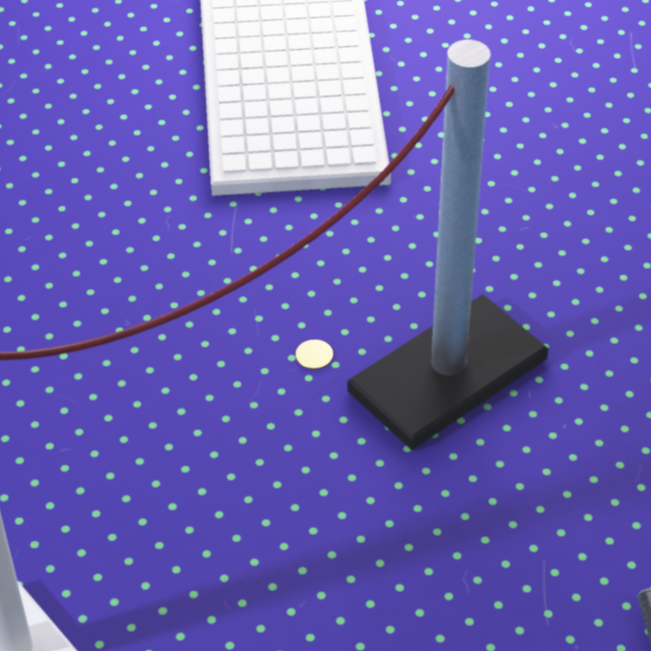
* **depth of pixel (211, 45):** 1.376 m
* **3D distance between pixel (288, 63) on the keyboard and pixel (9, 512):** 0.445 m
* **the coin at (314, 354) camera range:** 1.178 m
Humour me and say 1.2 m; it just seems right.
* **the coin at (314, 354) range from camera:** 1.178 m
